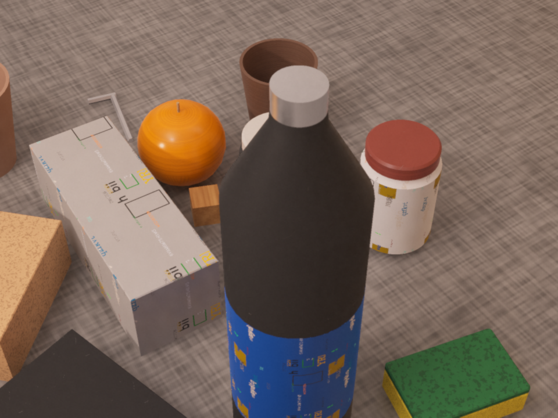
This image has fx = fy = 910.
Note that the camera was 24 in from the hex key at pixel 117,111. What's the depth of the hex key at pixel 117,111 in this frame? 24 in
